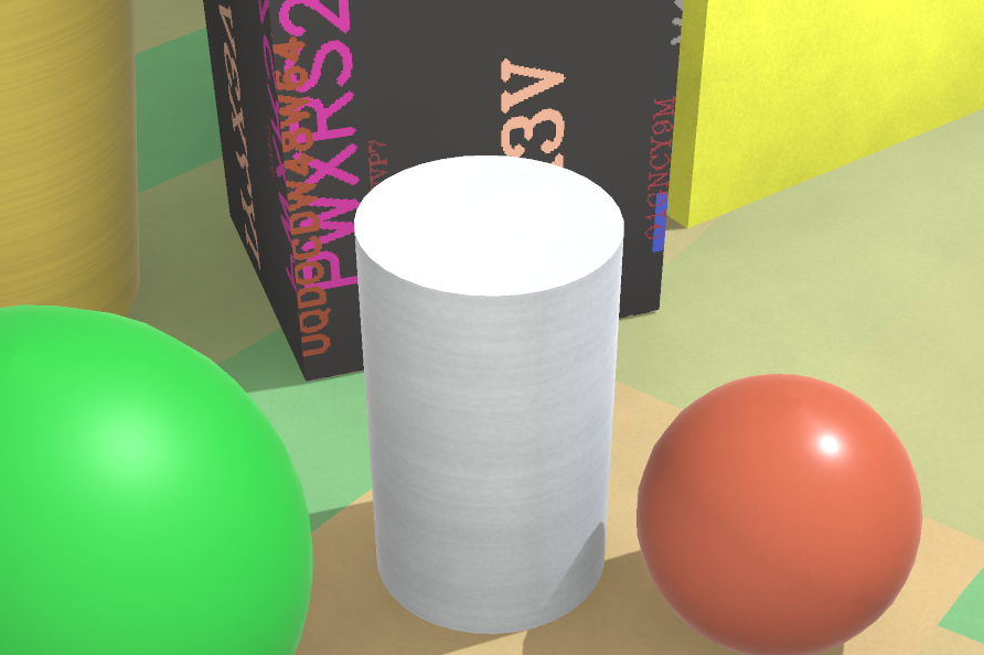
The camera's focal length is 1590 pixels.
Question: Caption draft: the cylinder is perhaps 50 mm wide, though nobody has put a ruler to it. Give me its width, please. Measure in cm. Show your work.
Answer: Distance from the camera ≈ 23.1 cm
Opposite edges: (367, 402), (613, 386)
Apparent span = sqrt((613 - 367)^2 + (402 - 386)^2) = 247 px
Actual span = distance from the camera * apparent span / focal length = 23.1 * 247 / 1590 = 3.6 cm
